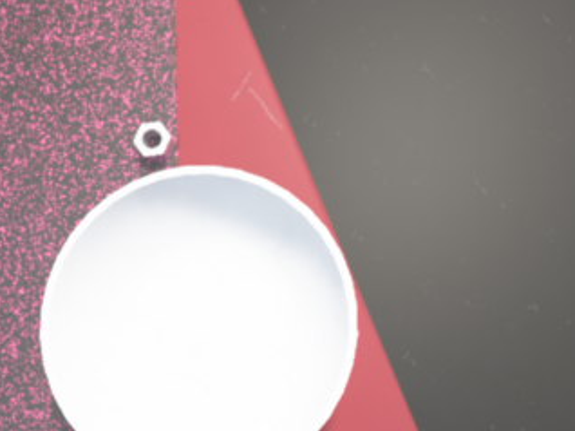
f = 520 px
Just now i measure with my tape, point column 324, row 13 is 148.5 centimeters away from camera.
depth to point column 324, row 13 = 148.5 centimeters
